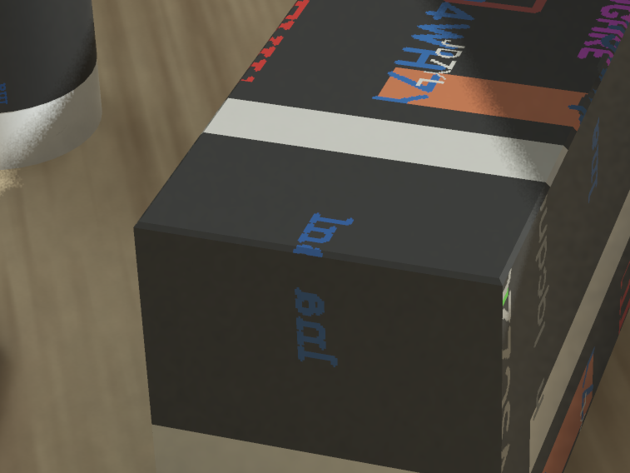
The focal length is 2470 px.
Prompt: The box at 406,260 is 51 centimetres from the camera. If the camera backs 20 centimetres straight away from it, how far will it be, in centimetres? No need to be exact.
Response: 71 centimetres

